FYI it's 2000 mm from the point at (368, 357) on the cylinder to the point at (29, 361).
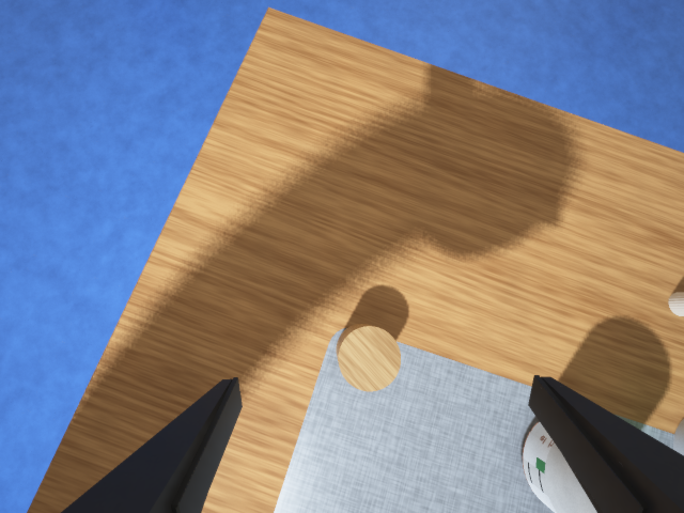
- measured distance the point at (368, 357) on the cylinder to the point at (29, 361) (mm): 2000
